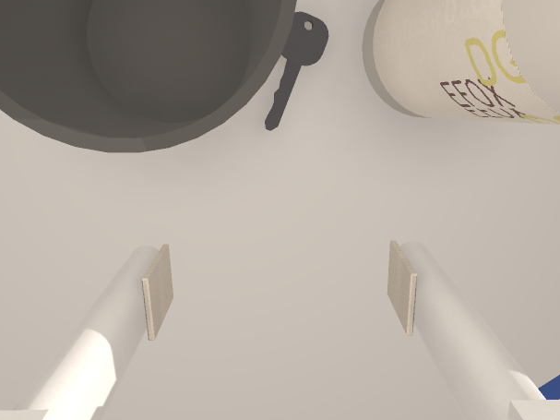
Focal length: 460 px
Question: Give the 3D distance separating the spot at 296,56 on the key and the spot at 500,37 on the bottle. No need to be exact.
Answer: 10 centimetres or so.

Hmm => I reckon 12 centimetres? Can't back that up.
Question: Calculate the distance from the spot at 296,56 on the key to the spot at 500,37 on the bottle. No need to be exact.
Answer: About 10 centimetres.

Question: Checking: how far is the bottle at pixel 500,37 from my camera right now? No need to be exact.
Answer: Roughly 10 centimetres from the viewpoint.

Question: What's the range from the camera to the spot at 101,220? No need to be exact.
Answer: It's 20 centimetres away.

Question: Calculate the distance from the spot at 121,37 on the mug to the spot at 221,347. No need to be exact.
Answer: Around 15 centimetres, point to point.

